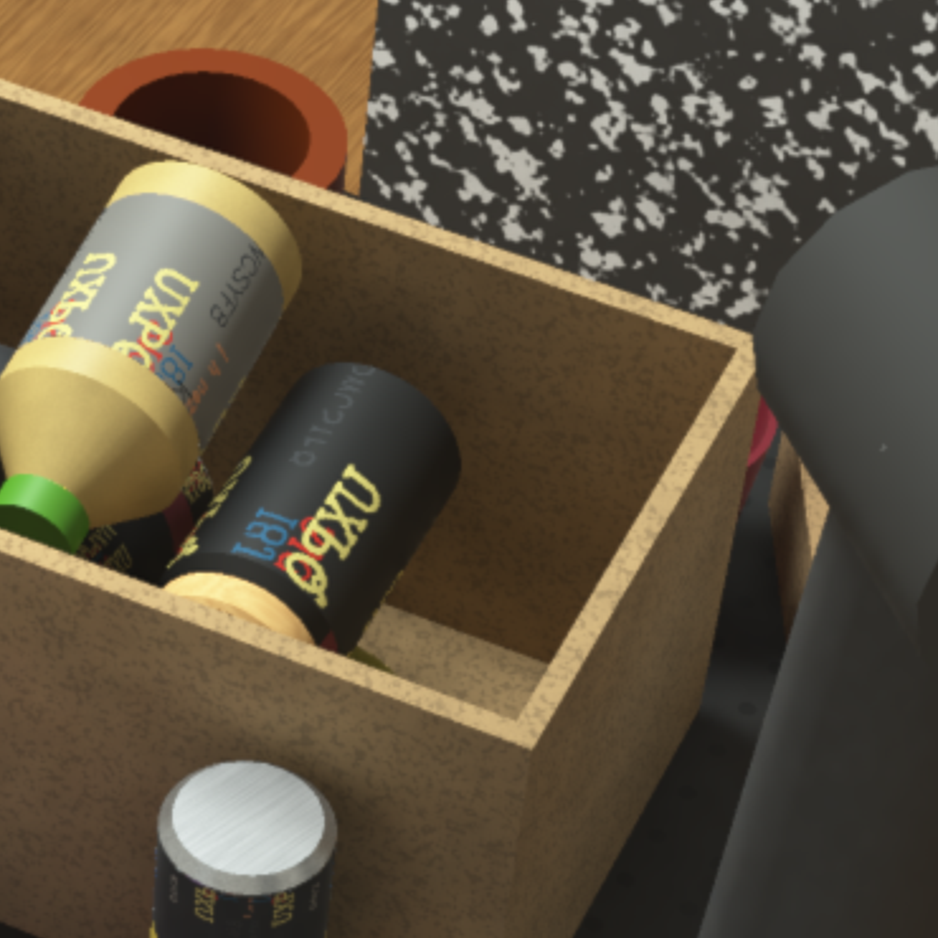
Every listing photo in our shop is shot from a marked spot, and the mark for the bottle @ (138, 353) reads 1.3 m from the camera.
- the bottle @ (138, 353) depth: 1.3 m
